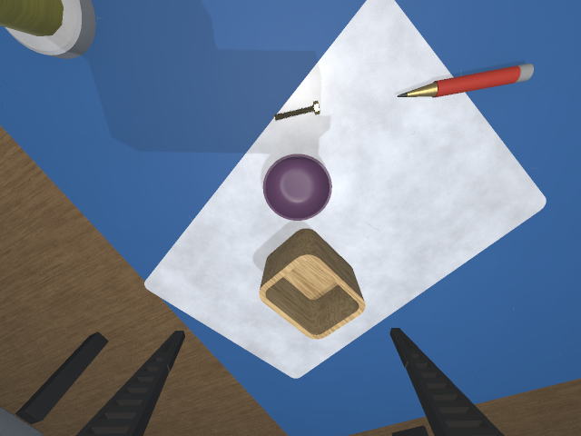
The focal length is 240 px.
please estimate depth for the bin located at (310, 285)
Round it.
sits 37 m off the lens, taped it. Roughly 37 centimeters. The 37 m figure must have the wrong number or unit.
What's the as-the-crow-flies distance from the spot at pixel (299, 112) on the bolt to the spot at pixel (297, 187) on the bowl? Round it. 9 centimeters
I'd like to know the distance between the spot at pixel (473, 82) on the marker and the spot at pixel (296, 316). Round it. 34 centimeters
